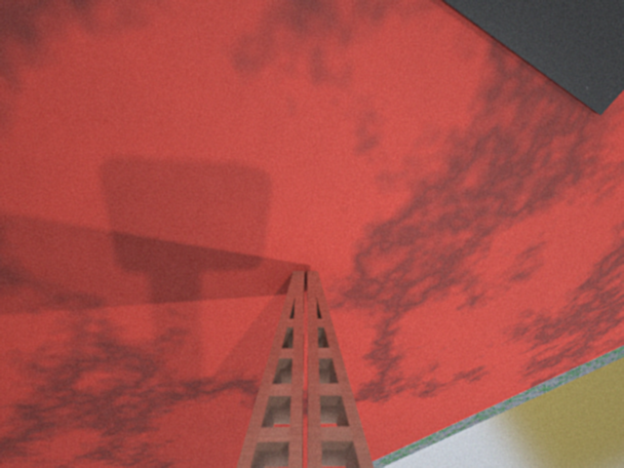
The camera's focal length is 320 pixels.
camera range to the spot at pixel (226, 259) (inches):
5
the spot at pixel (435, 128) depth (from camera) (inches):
4
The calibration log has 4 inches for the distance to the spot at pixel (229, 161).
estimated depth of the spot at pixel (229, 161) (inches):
4
